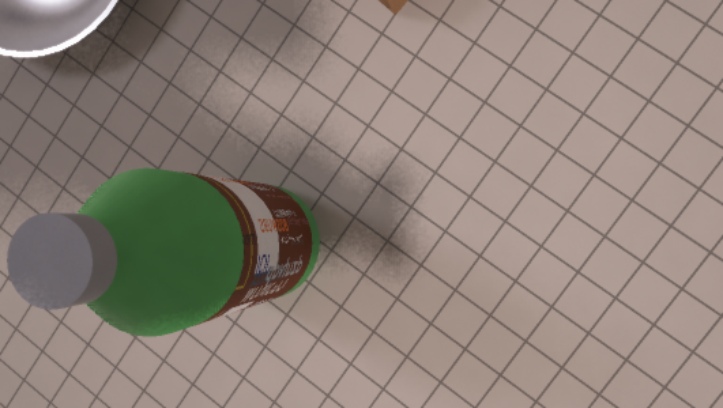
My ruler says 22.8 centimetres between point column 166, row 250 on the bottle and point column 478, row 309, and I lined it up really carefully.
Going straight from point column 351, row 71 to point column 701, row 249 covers 25.4 centimetres.
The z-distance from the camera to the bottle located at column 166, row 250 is 29.1 centimetres.
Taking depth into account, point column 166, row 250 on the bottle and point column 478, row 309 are 22.8 centimetres apart.
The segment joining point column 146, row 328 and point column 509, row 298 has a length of 23.5 centimetres.
